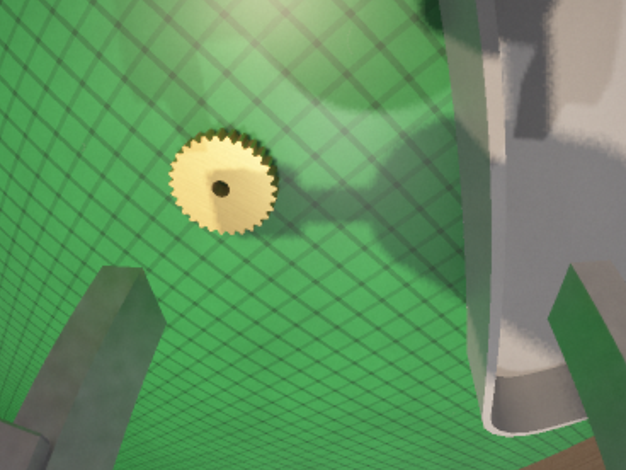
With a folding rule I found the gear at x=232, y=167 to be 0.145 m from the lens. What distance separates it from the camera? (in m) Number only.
0.145

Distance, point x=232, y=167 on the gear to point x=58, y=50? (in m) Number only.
0.091

